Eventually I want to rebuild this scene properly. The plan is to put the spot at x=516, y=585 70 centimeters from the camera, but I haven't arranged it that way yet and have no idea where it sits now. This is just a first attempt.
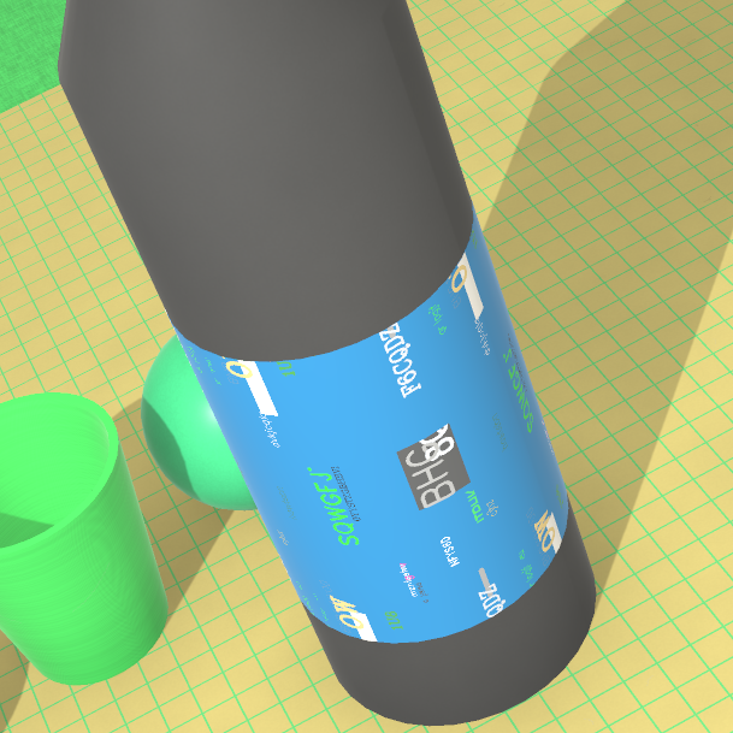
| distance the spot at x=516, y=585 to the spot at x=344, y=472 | 8 centimeters |
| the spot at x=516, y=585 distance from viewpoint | 62 centimeters |
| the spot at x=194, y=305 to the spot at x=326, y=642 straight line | 15 centimeters |
